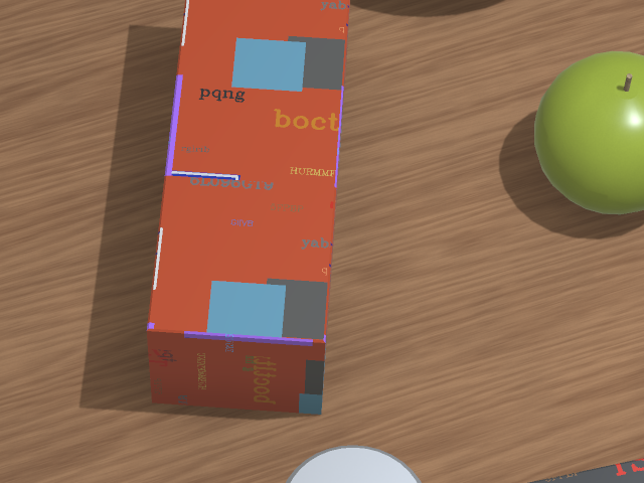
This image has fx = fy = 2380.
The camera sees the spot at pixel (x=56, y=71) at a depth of 1.128 m.
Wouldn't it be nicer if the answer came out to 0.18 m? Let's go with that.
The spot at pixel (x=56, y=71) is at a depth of 1.128 m.
